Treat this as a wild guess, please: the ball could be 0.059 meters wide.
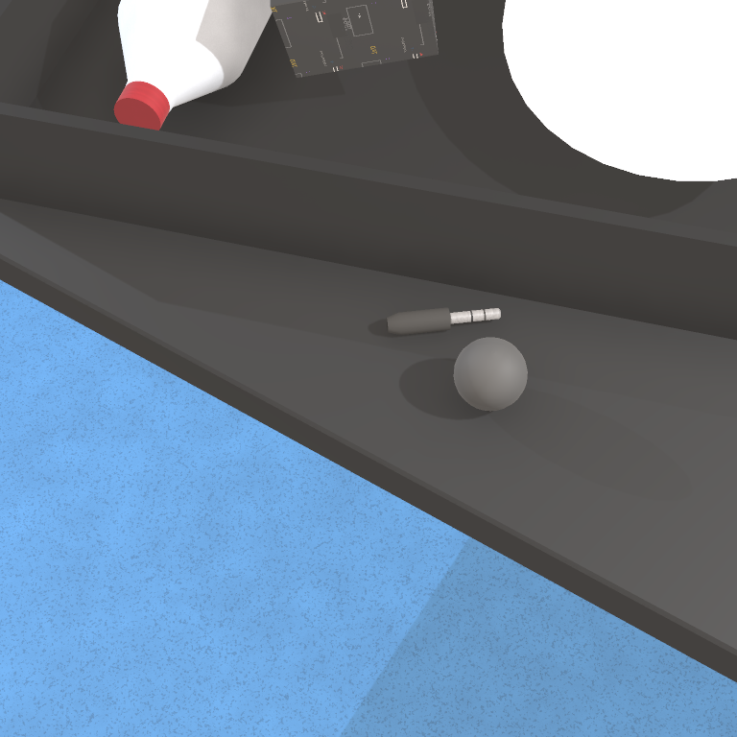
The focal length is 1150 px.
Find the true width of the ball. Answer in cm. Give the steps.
Depth ≈ 60.8 cm
Endpoints: (454, 373), (527, 373)
Size in the image = 527 - 454 = 73 px
Actual size = depth * size in the image / focal length = 60.8 * 73 / 1150 = 3.9 cm
